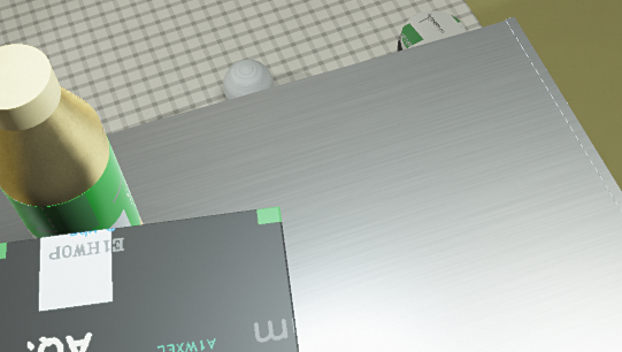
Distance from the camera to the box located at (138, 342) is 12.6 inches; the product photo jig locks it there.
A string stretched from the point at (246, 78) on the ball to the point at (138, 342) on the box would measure 32.5 inches.
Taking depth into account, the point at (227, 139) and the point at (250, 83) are 26.3 inches apart.
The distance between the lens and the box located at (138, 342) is 12.6 inches.
